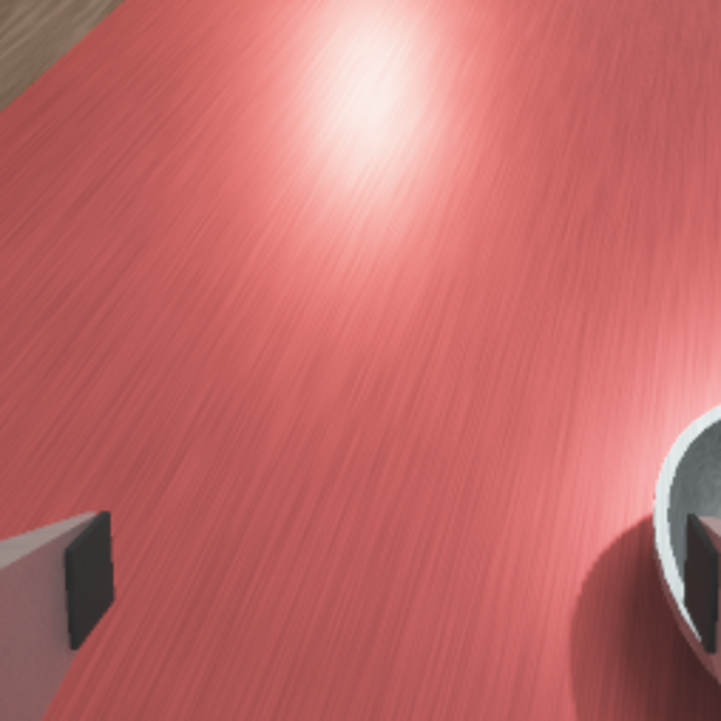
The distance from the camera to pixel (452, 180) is 0.309 m.
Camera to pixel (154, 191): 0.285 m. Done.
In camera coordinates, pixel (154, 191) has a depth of 0.285 m.
